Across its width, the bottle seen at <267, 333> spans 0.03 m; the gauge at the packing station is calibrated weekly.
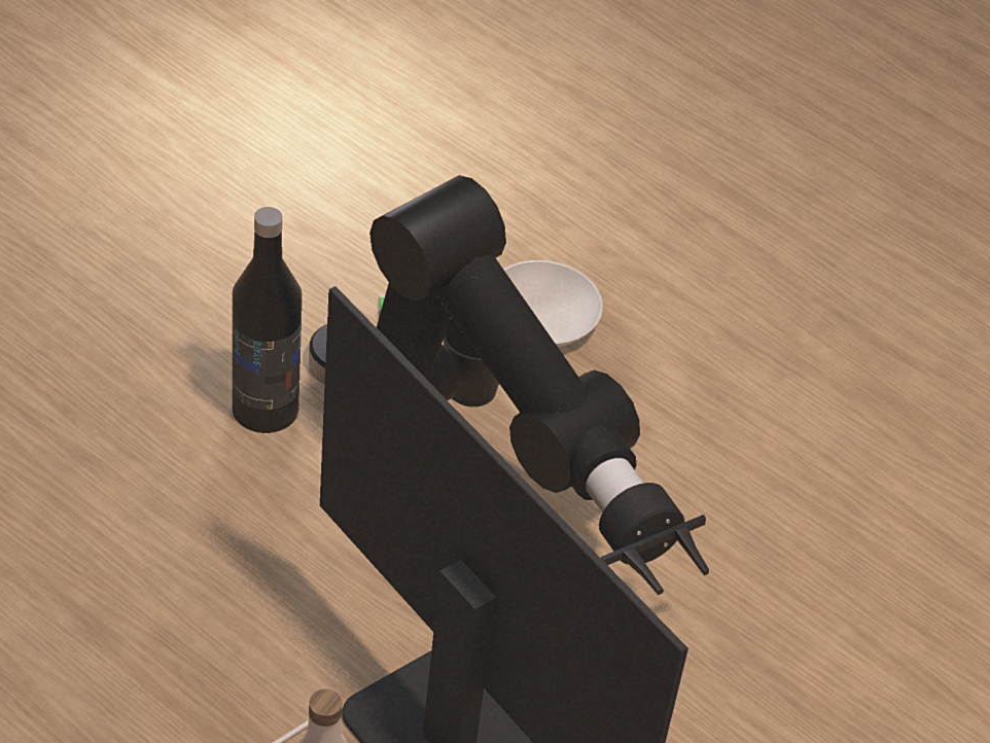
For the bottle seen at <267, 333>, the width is 0.03 m.
